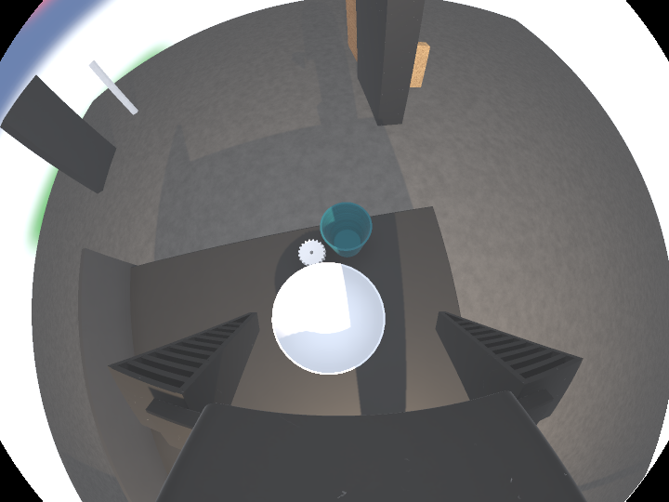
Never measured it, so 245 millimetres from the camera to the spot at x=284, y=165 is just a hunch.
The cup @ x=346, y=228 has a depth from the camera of 446 millimetres.
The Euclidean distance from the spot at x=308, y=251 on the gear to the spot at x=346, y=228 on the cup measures 82 millimetres.
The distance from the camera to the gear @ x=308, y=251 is 432 millimetres.
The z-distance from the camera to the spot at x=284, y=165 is 1347 millimetres.
